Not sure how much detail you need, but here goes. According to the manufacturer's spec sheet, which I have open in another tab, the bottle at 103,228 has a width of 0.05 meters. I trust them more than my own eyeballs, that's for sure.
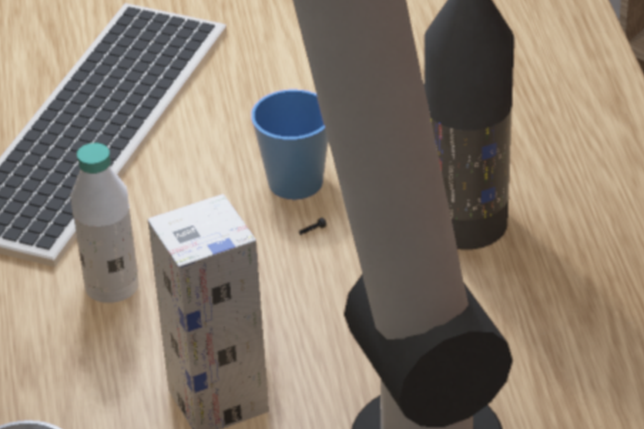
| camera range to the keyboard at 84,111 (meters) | 2.12 |
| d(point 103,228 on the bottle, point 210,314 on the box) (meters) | 0.21 |
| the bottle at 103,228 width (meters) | 0.05 |
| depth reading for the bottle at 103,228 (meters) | 1.87 |
